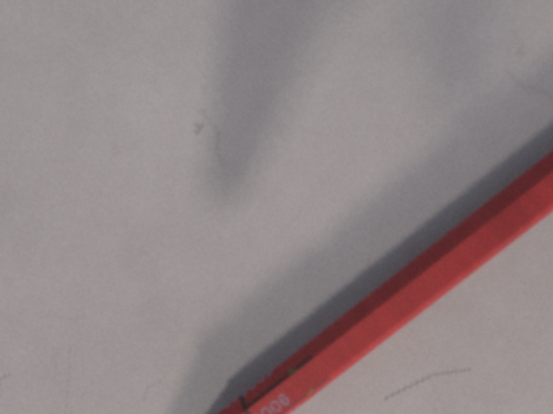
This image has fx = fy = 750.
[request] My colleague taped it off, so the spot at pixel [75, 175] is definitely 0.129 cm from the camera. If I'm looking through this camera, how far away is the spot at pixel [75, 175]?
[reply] I think there's been a mix-up: it looks like 0.129 m, not 0.129 cm.
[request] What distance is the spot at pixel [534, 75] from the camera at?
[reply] Around 0.12 m.
